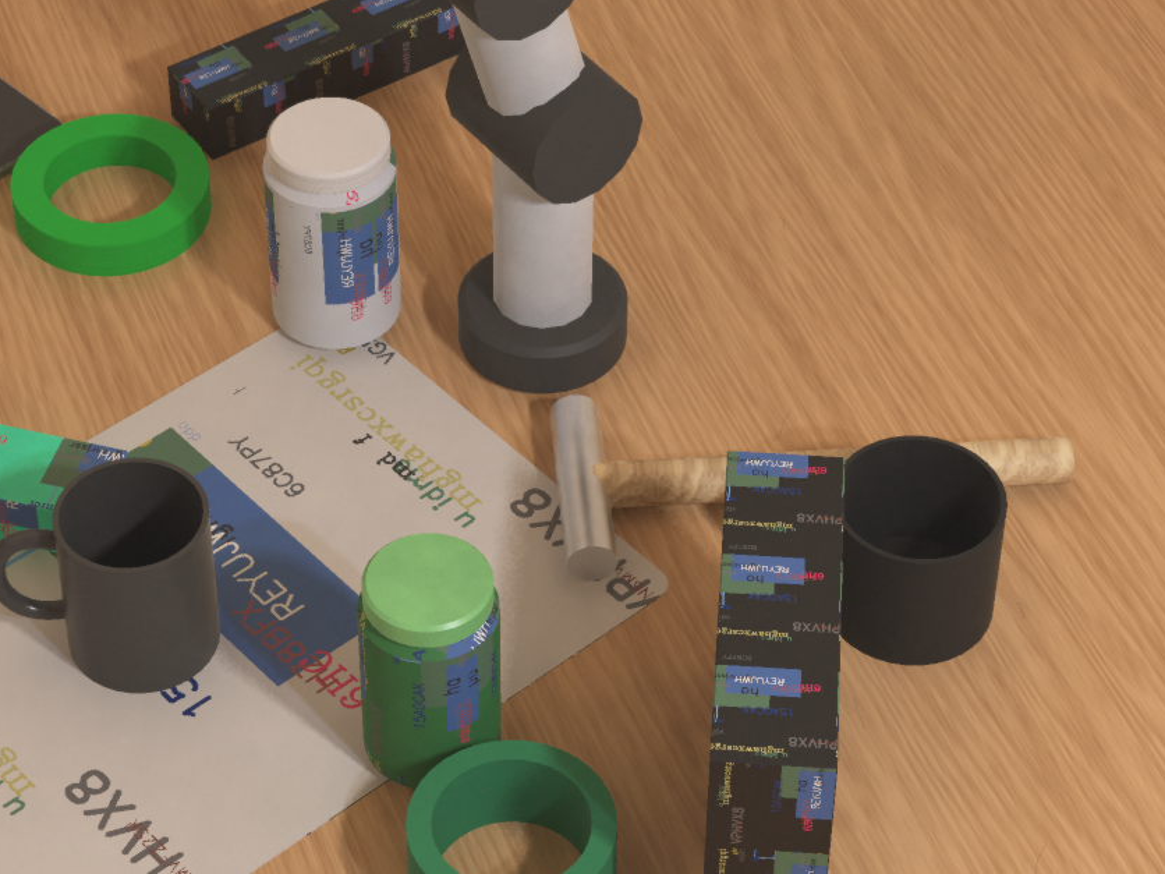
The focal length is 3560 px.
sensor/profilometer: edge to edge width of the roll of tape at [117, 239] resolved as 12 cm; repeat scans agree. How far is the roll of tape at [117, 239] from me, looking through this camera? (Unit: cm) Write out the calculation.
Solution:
True size = 12.0 cm (from the question)
Endpoints: (13, 202), (209, 187)
Size in pixels = √((209 − 13)² + (202 − 187)²) = 197 px
Depth = focal length × true size ÷ size in pixels = 3560 × 12.0 ÷ 197 = 216.9 cm
